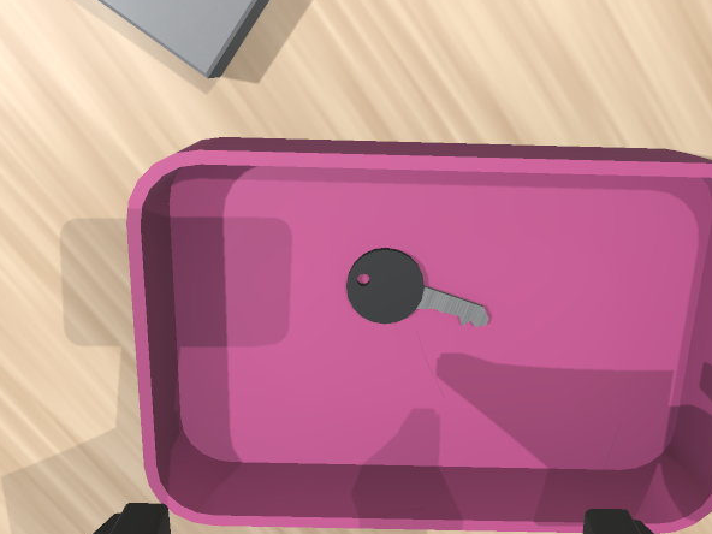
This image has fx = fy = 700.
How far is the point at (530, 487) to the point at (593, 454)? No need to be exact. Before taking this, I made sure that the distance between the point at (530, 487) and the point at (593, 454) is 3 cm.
3 cm
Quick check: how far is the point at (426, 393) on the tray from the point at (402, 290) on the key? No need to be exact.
about 4 cm
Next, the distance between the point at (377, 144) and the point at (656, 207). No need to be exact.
about 10 cm
